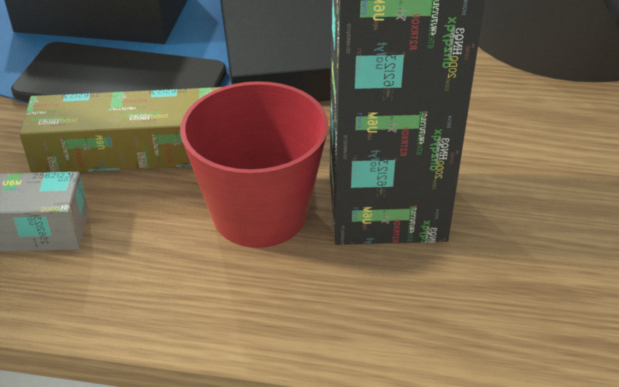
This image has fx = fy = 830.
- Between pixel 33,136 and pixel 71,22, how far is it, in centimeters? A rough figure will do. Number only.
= 18
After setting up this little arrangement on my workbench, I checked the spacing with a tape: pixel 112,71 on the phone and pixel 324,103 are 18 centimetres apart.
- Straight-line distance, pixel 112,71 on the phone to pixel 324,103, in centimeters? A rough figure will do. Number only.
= 18
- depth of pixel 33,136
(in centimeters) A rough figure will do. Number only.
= 59
